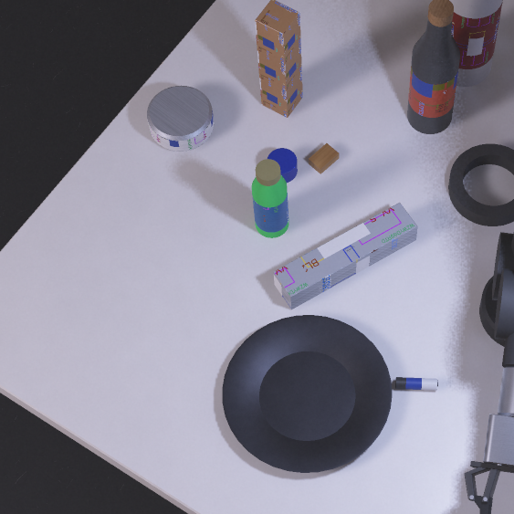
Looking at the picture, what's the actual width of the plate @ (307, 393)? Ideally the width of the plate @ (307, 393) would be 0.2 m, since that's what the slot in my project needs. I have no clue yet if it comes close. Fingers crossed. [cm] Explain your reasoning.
Distance: about 169.7 cm
Opposite edges: (222, 393), (392, 393)
Size in the image = 392 - 222 = 170 px
Focal length: about 1420 px
Physical size = distance * size in the image / focal length = 169.7 * 170 / 1420 = 20.3 cm
